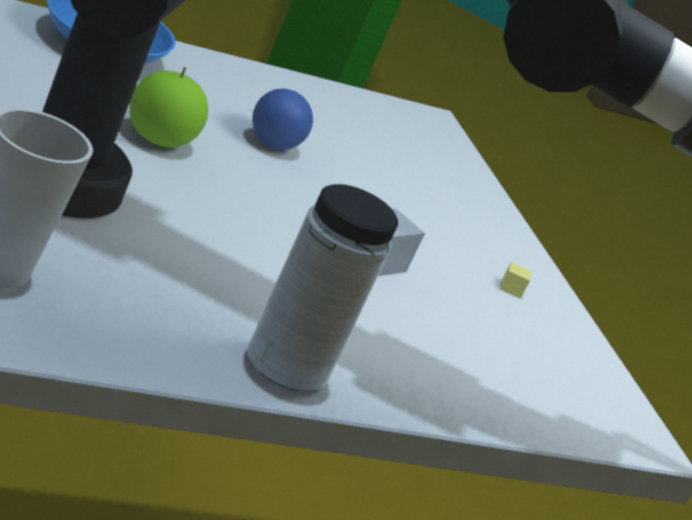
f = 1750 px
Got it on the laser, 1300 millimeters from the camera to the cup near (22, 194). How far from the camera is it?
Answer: 1300 millimeters
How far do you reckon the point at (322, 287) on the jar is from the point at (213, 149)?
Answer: 413 millimeters
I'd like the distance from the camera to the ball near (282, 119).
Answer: 1732 millimeters
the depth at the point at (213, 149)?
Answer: 1712 millimeters
